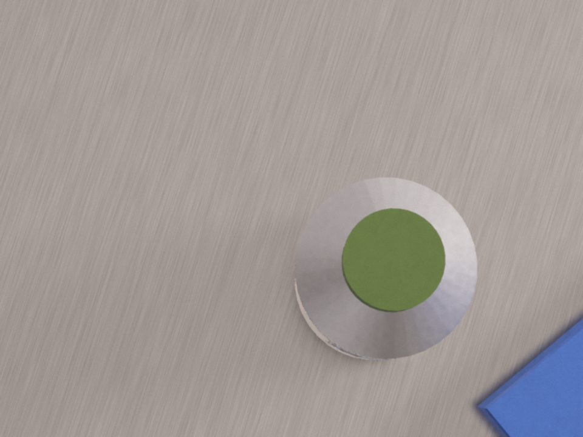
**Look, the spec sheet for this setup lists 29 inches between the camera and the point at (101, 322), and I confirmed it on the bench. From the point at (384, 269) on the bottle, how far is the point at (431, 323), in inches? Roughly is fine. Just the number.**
2

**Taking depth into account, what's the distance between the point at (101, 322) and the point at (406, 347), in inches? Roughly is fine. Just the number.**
7

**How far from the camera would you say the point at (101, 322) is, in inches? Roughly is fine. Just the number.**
29

